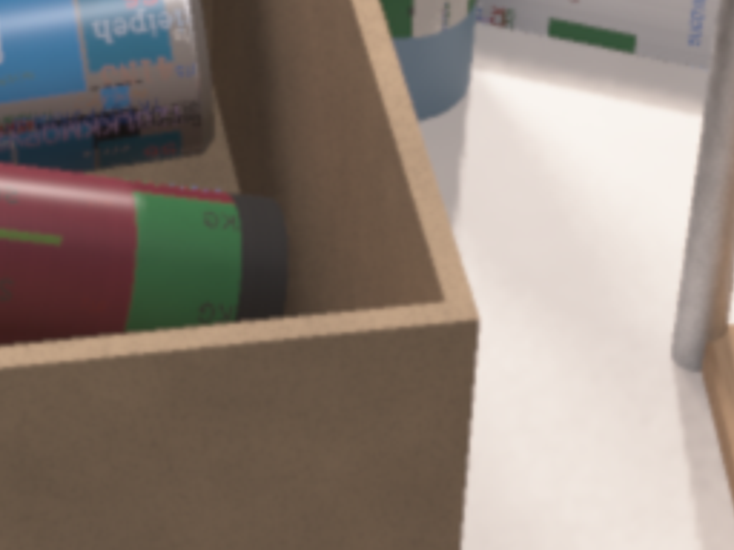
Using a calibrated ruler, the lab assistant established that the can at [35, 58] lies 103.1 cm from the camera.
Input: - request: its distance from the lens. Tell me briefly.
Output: It's 103.1 cm.
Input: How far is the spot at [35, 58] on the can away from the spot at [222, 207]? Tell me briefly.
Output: I get 7.9 cm.
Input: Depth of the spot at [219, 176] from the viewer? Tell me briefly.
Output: It's 120.3 cm away.
